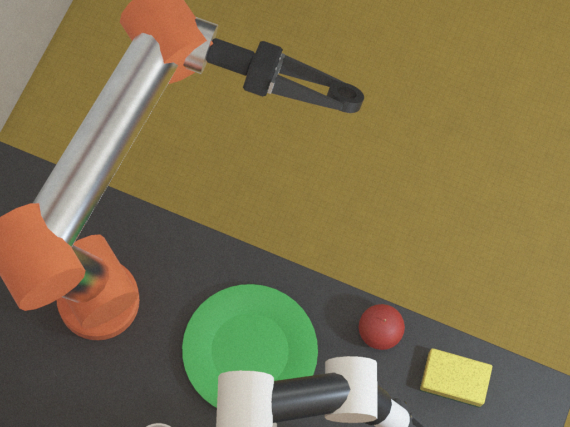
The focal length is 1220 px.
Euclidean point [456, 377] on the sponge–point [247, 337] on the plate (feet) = 1.2
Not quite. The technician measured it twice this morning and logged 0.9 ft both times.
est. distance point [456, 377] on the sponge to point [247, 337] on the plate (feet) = 0.9
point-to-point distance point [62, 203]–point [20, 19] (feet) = 3.2
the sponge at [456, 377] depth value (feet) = 5.2
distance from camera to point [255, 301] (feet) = 5.3
